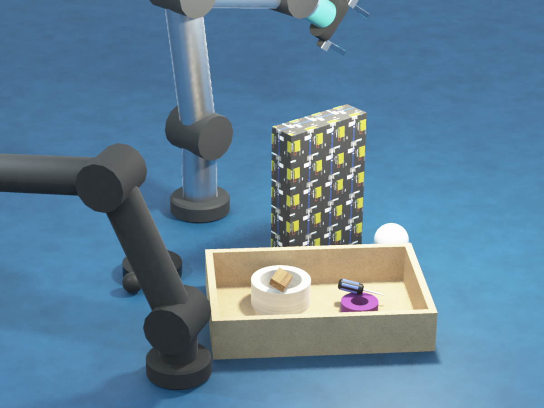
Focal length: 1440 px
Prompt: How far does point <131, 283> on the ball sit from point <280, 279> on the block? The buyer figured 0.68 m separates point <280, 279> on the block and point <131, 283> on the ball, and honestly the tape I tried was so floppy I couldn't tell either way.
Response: 0.28 m

